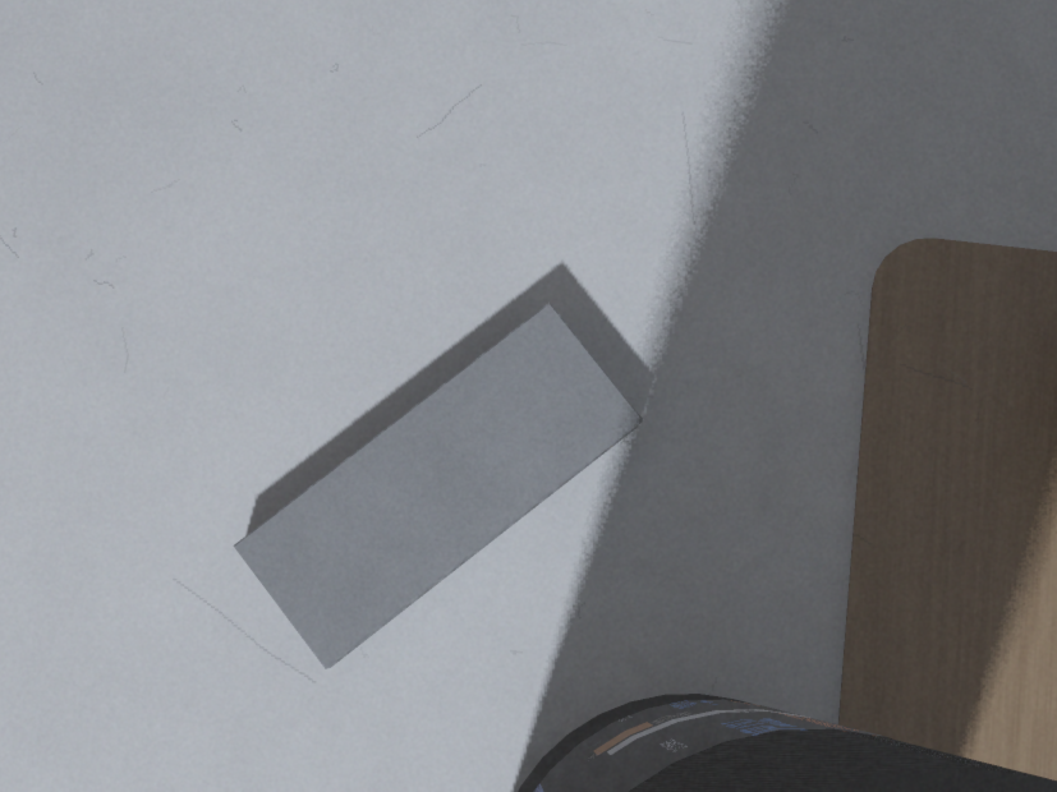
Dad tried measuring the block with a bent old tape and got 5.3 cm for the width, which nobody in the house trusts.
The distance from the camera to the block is 41.1 cm.
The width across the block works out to 3.3 cm.
